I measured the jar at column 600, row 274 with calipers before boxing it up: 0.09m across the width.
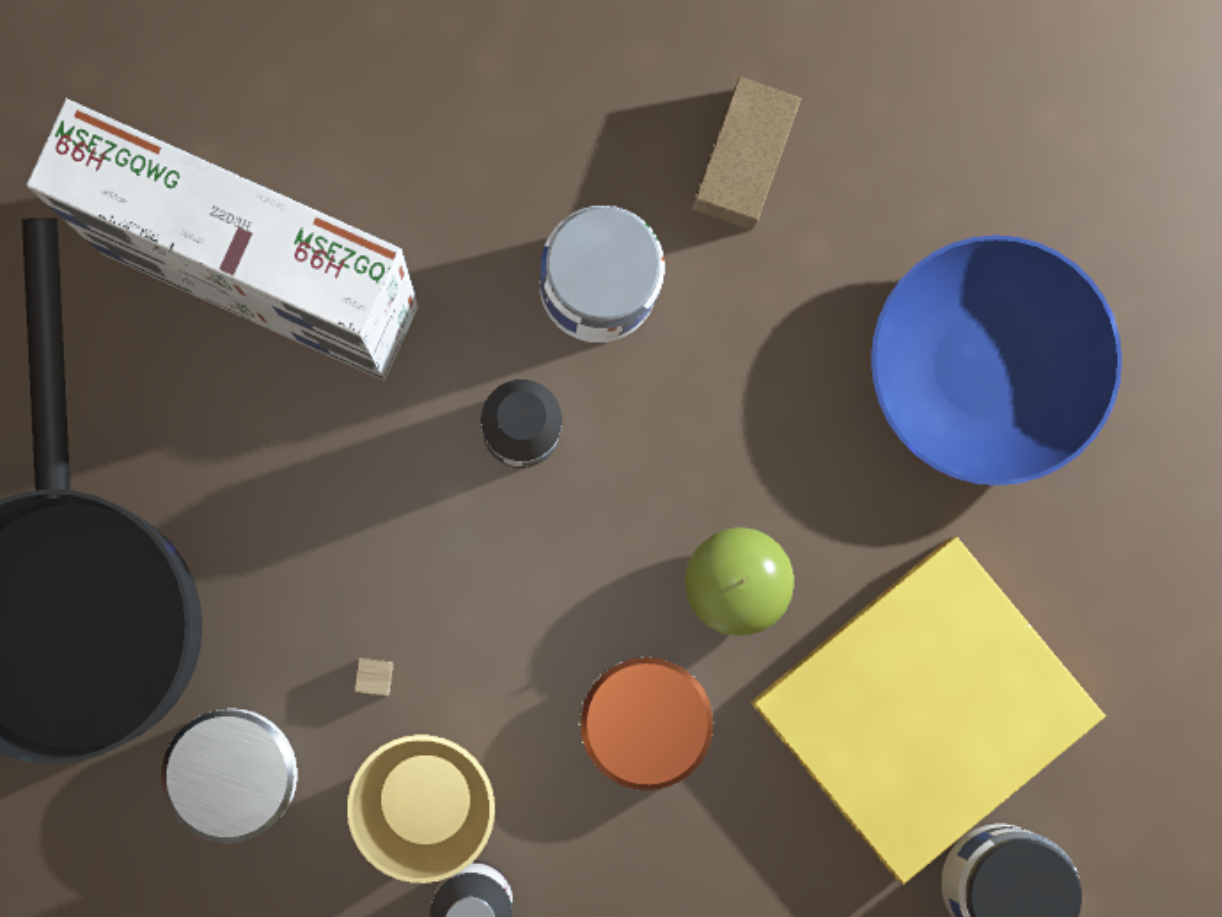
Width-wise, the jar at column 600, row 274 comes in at 0.09m.
